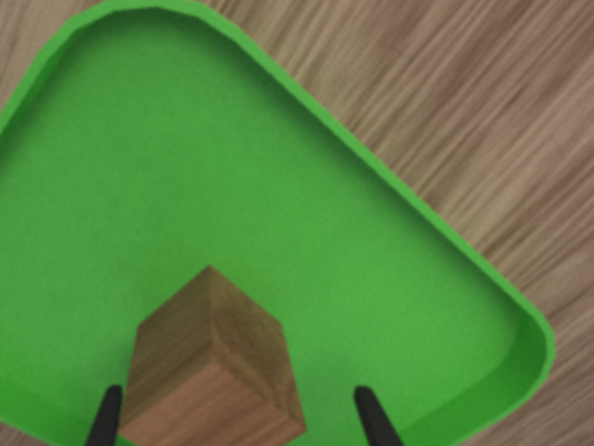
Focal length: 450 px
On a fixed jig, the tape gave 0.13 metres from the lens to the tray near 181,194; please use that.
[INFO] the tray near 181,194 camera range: 0.13 metres
